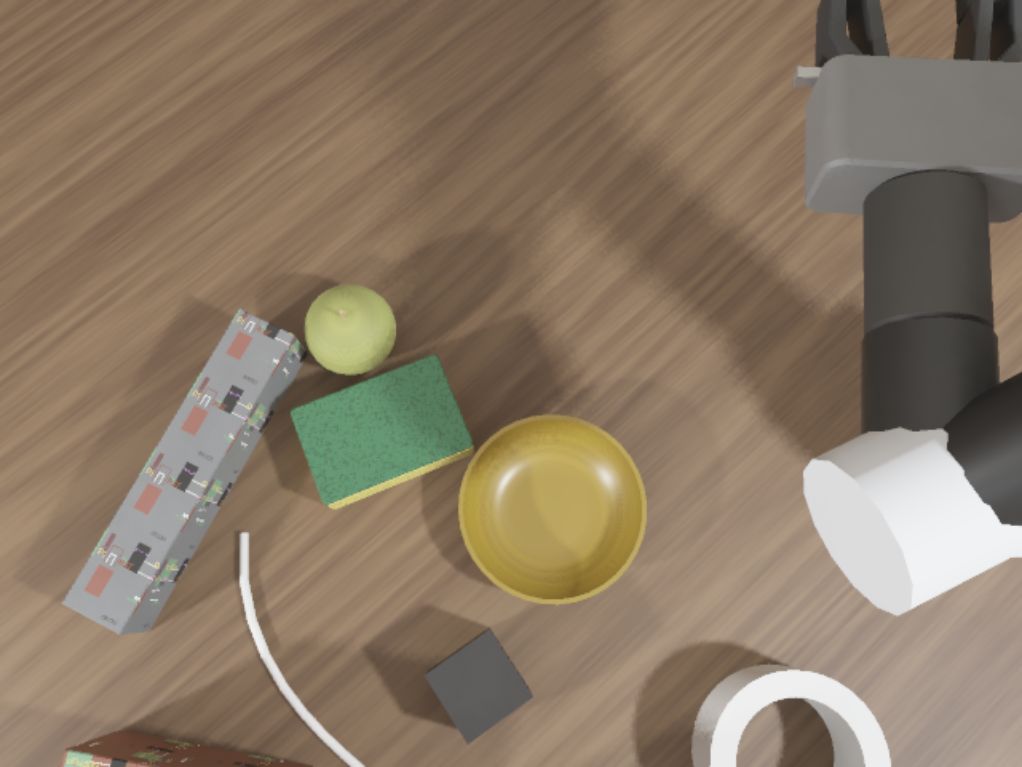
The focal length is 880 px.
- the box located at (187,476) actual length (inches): 8.2
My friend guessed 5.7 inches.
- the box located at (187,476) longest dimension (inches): 8.2
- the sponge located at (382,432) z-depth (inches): 22.3
